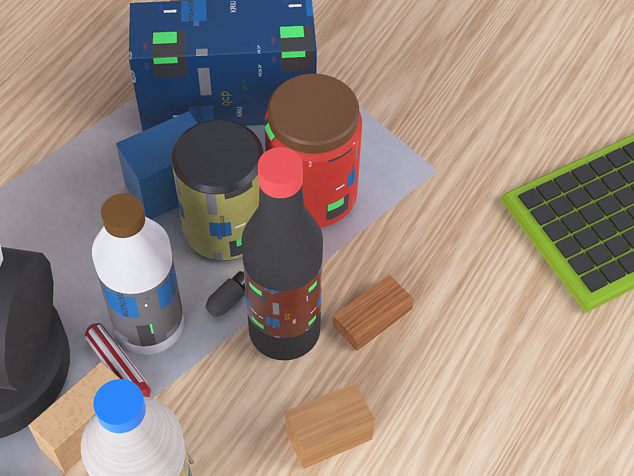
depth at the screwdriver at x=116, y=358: 91.7 centimeters.
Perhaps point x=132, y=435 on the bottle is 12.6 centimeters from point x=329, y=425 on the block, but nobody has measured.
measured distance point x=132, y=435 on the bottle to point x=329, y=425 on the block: 20.6 centimeters.
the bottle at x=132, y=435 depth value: 70.2 centimeters.
